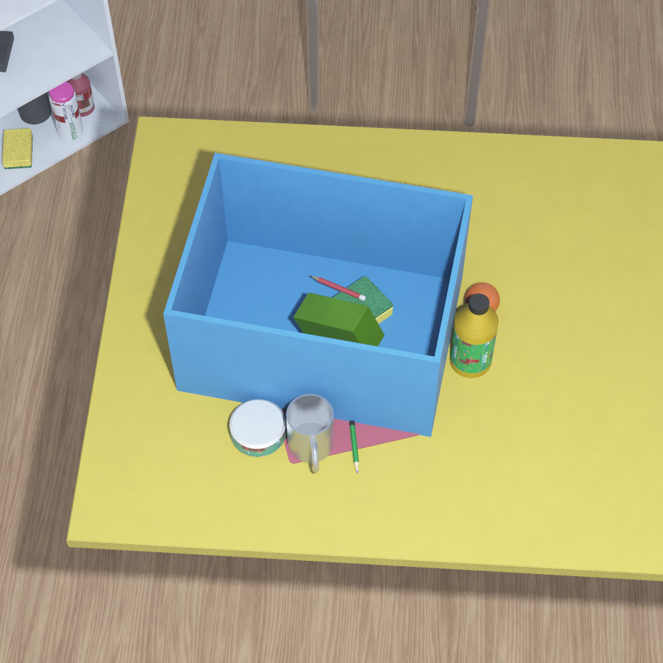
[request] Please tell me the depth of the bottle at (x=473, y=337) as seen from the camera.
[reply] In camera coordinates, the bottle at (x=473, y=337) has a depth of 2.22 metres.
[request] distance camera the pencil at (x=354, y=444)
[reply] The distance from the camera to the pencil at (x=354, y=444) is 2.25 metres.
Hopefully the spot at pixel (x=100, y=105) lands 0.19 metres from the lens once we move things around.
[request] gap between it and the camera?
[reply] Measured from the camera, the spot at pixel (x=100, y=105) is 3.63 metres away.
